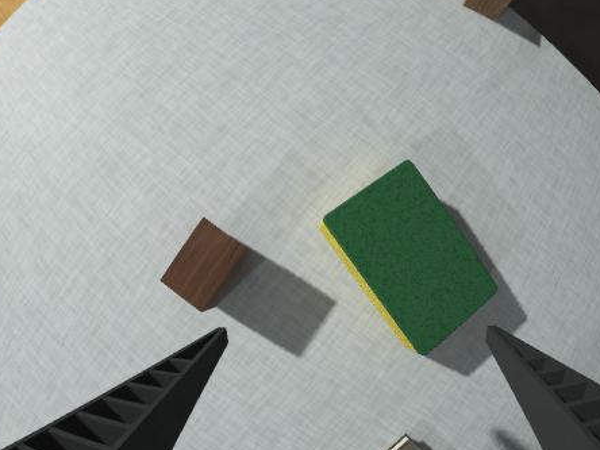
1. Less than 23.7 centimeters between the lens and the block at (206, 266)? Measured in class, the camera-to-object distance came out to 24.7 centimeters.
No
